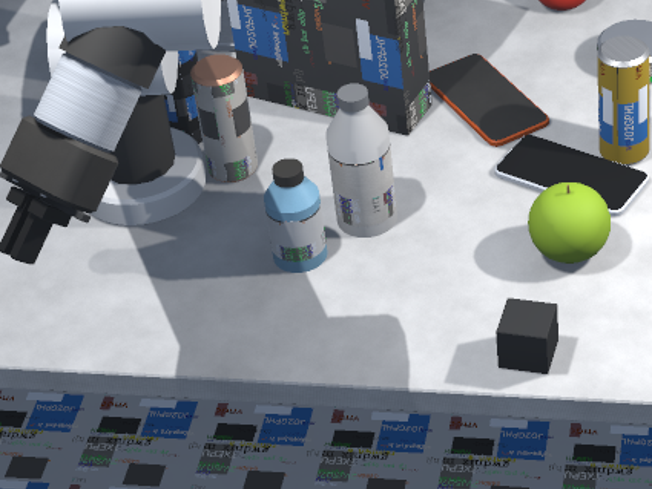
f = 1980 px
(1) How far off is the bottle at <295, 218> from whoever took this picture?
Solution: around 1.9 m
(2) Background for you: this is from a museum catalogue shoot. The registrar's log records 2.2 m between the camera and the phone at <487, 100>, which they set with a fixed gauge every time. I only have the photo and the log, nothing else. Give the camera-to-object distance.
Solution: 2.2 m
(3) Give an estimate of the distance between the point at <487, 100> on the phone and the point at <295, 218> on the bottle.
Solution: around 0.3 m
